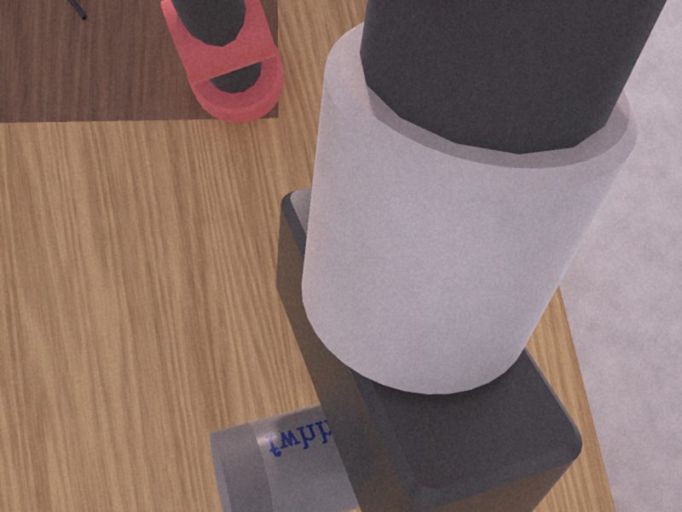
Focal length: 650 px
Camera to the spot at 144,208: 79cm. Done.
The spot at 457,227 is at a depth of 15.5cm.
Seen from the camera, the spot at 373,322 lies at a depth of 19cm.
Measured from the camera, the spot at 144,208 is 79cm away.
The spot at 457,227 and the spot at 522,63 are 4cm apart.
